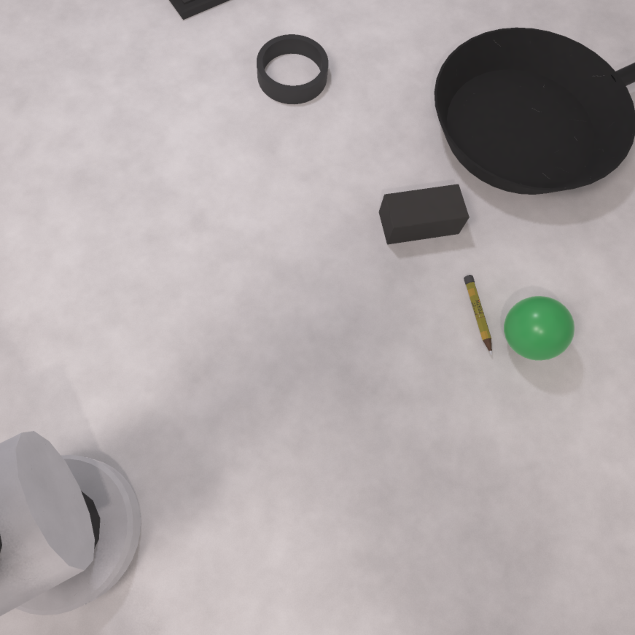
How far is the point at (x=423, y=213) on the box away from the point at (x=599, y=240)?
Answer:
around 221 millimetres
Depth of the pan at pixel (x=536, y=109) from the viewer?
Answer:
around 694 millimetres
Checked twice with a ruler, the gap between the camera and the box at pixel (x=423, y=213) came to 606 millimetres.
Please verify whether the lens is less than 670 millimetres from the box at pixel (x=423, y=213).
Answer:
yes
